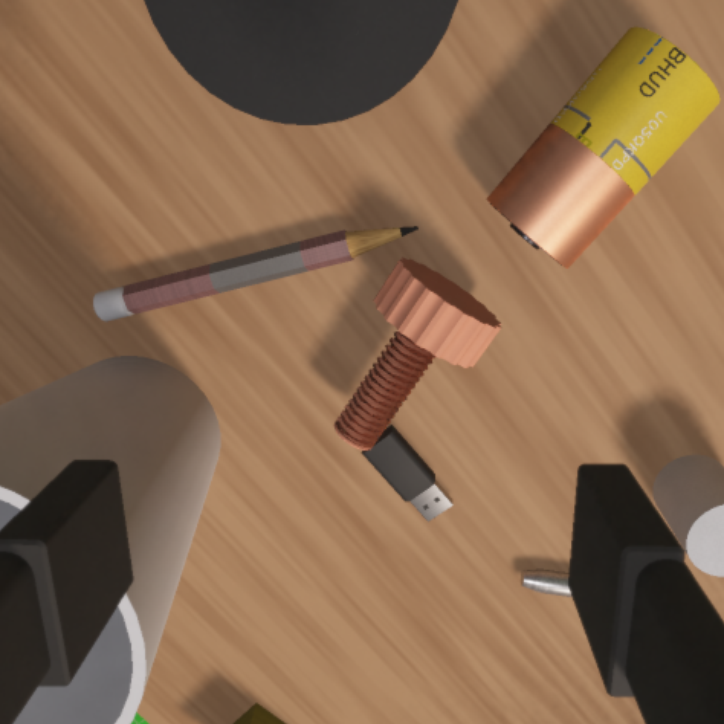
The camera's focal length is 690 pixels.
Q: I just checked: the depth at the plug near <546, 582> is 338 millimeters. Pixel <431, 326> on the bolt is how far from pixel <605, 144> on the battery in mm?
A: ~89 millimeters.
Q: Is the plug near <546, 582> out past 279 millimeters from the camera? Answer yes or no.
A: Yes.
